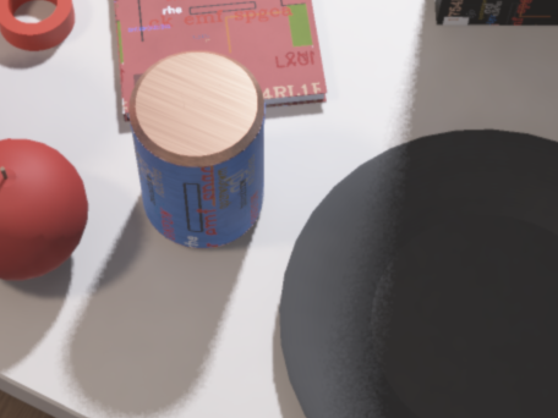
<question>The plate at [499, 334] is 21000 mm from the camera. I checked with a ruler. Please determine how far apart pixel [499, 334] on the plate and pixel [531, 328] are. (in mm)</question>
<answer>19 mm</answer>
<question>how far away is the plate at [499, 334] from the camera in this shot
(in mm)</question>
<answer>That 21000 mm doesn't fit this picture. I'd estimate 786 mm.</answer>
